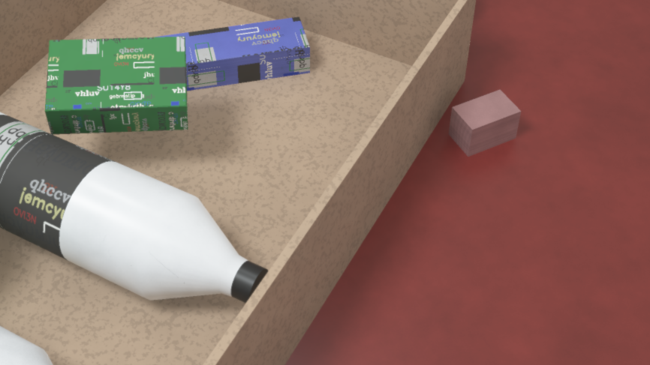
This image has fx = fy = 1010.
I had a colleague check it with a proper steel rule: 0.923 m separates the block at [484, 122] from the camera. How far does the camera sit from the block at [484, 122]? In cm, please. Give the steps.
Depth ~ 92.3 cm (given)
No estimate is needed, so the answer is 92.3 cm.
